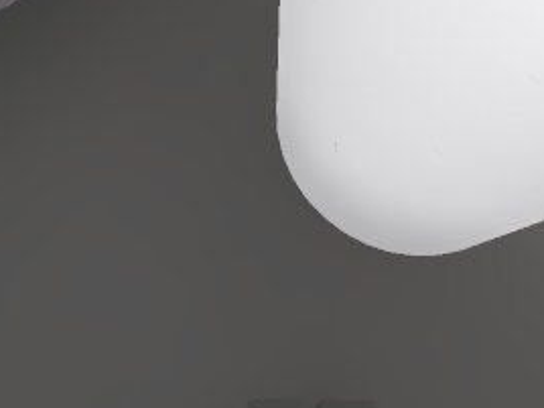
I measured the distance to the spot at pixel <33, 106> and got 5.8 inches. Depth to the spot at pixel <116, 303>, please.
5.4 inches

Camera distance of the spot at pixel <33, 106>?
5.8 inches

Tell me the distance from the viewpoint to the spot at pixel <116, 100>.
5.9 inches

